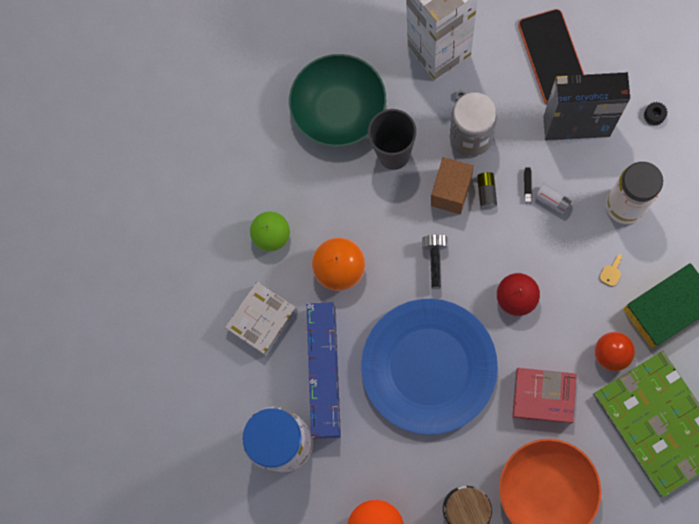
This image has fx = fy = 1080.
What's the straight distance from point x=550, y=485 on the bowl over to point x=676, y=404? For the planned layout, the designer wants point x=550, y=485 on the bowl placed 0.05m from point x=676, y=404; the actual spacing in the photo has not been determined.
0.21m
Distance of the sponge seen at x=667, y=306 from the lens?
1.55m
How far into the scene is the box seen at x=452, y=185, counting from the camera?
1.59m
